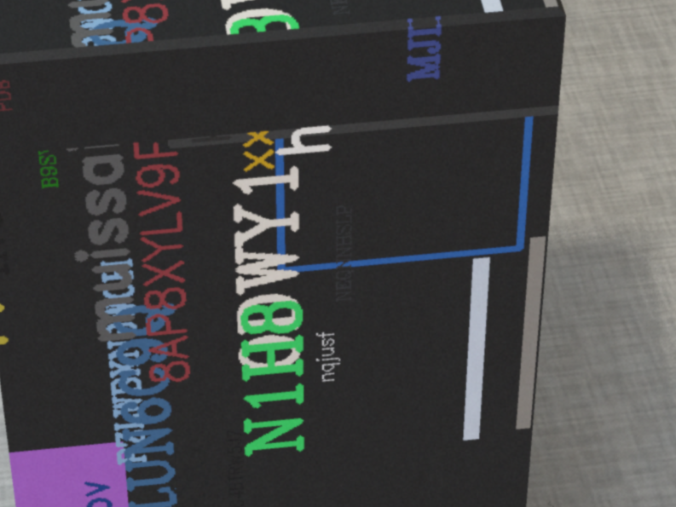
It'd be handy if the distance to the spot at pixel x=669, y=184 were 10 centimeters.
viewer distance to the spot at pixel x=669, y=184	53 centimeters
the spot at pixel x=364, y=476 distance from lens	31.9 centimeters
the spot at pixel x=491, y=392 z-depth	31.2 centimeters
